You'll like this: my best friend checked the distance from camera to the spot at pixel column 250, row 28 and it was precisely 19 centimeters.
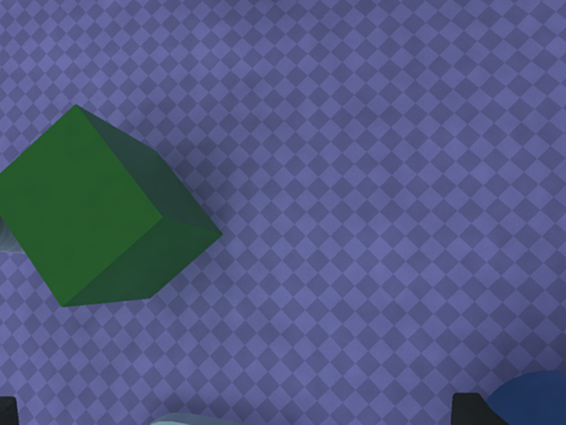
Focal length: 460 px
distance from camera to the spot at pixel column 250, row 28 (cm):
19
